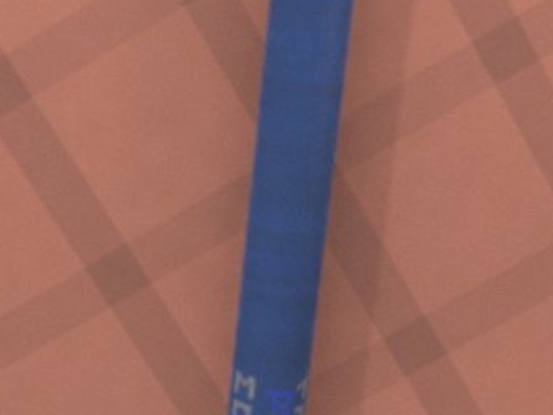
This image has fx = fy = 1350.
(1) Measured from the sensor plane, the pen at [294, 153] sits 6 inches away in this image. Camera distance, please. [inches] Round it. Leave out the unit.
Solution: 6
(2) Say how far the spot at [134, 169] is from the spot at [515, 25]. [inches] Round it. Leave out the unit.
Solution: 2
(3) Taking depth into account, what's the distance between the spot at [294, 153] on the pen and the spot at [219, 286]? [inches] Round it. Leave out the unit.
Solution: 1
